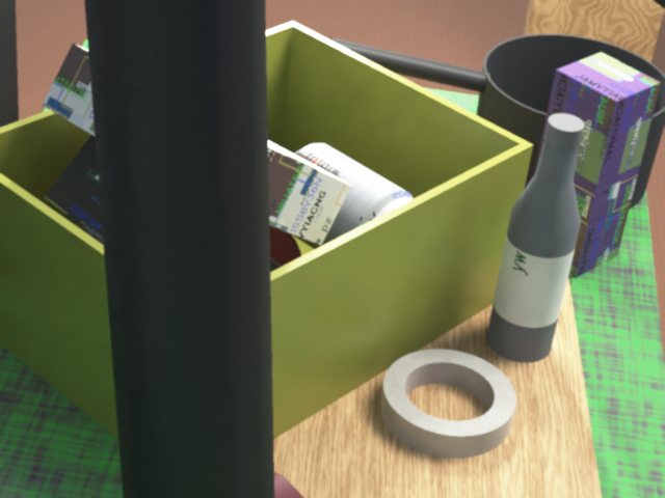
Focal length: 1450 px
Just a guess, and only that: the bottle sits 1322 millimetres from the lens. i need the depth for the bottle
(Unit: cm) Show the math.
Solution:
Physical span ~ 5.9 cm
Edges: (507, 230), (574, 245)
Apparent span = sqrt((574 - 507)**2 + (245 - 230)**2) = 69 px
Distance = focal length * physical span / apparent span = 1450 * 5.9 / 69 = 124.0 cm
